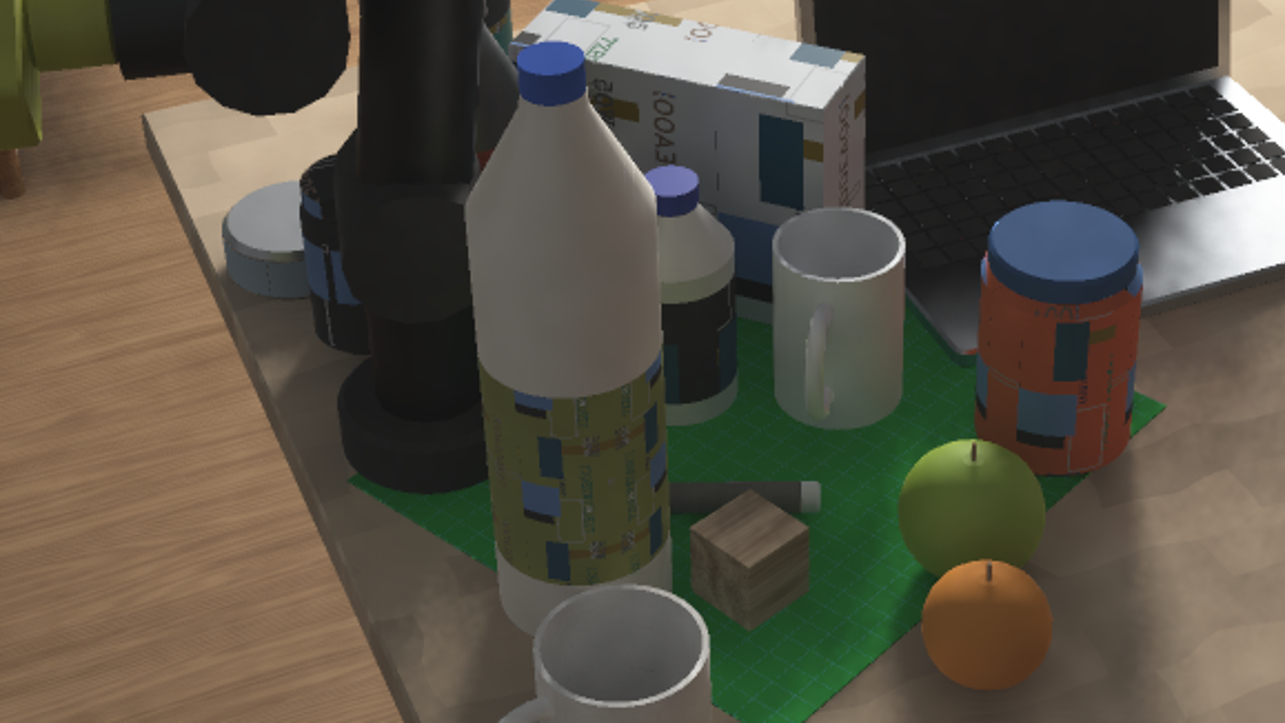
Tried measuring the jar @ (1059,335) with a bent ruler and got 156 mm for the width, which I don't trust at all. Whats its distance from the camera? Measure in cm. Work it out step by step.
Physical size ≈ 8.1 cm
Opposite edges: (980, 335), (1137, 342)
Apparent size = √((1137 − 980)² + (342 − 335)²) = 157 px
Focal length ≈ 2560 px
Depth = focal length × physical size ÷ apparent size = 2560 × 8.1 ÷ 157 = 132.1 cm
